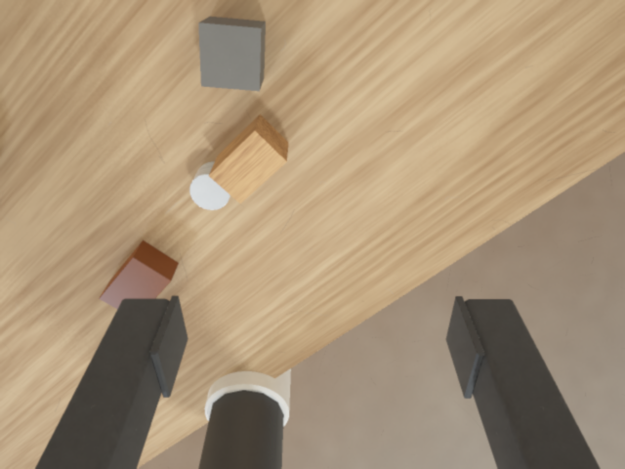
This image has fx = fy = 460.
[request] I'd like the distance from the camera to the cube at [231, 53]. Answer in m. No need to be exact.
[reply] 0.28 m.
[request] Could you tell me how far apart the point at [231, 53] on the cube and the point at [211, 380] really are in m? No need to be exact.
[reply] 0.34 m.
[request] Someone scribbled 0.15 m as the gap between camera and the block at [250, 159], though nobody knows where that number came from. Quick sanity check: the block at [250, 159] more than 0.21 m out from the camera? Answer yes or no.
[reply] Yes.
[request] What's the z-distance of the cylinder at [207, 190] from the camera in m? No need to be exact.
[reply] 0.34 m.
